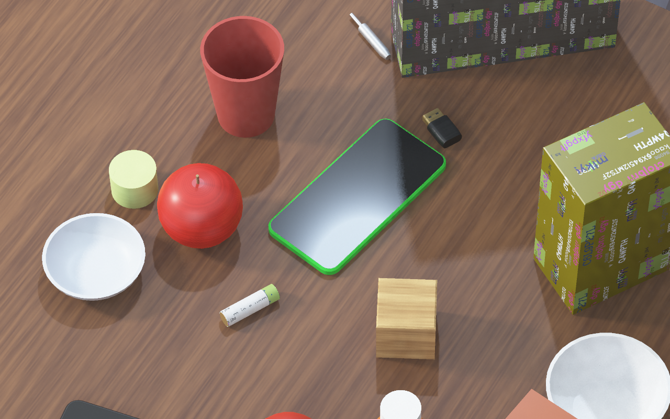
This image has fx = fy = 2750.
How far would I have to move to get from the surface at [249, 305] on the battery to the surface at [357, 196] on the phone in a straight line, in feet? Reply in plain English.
approx 0.5 ft
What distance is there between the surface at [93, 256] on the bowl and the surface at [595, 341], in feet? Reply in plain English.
Around 1.4 ft.
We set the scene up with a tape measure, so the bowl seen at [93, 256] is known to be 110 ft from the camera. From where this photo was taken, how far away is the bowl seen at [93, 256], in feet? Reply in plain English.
Roughly 7.5 ft. The 110 ft figure must have the wrong number or unit.
